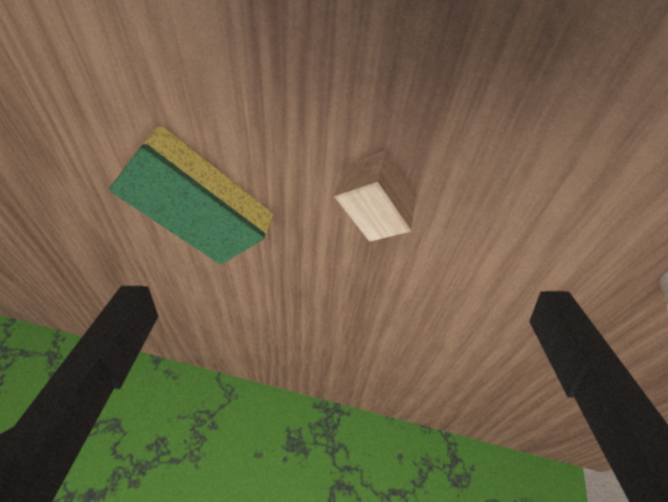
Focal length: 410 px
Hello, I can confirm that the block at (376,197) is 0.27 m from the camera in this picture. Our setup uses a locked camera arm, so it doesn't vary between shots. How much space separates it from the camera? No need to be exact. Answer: Relative to the camera, the block at (376,197) sits at a depth of 0.27 m.
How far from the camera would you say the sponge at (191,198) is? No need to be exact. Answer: The range from the camera to the sponge at (191,198) is 0.32 m.
